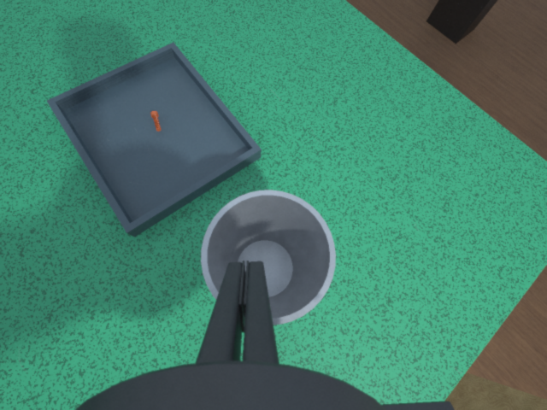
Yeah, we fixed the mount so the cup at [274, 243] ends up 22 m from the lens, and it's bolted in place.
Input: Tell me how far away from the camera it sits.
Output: Roughly 21.7 cm. The 22 m figure must have the wrong number or unit.
